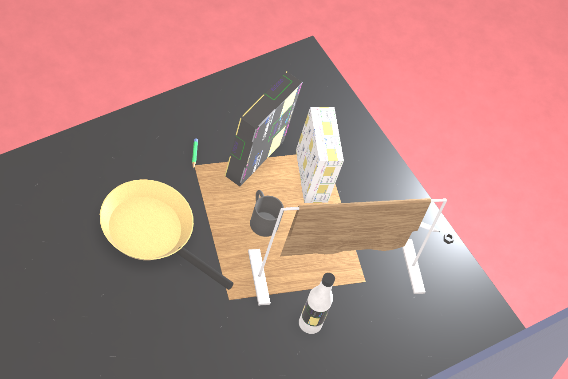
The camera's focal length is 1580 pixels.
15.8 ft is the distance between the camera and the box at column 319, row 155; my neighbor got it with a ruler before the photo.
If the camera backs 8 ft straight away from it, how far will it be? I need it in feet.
23.8 ft
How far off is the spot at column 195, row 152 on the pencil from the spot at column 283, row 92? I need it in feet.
1.3 ft
